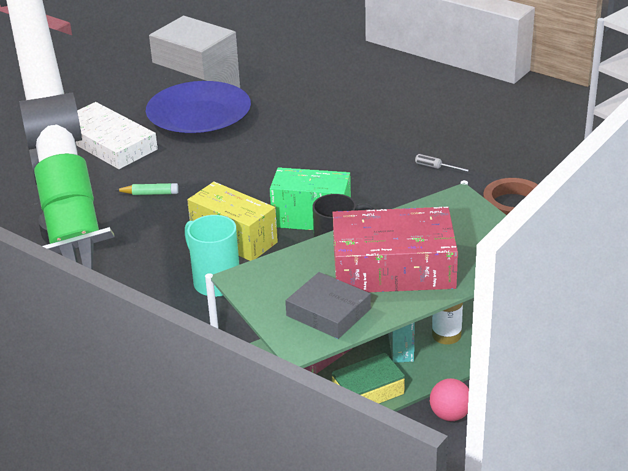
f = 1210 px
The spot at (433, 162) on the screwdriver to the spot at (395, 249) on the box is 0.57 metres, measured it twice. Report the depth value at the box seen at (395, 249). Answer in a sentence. The depth is 1.59 metres.
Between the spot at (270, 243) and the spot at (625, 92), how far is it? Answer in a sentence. I get 1.7 metres.
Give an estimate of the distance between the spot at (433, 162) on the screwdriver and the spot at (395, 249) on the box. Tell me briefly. Straight line: 0.57 metres.
